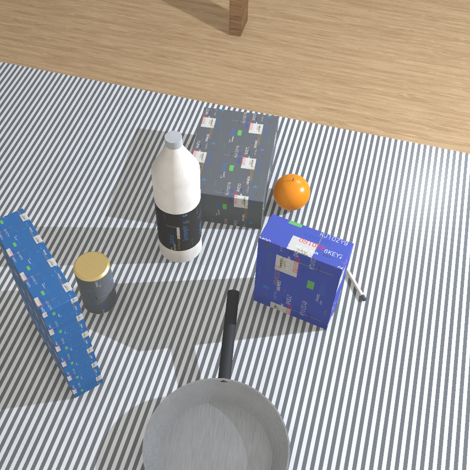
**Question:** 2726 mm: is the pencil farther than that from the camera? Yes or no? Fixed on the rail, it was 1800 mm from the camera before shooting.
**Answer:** no

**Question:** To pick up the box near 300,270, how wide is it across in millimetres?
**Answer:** 211

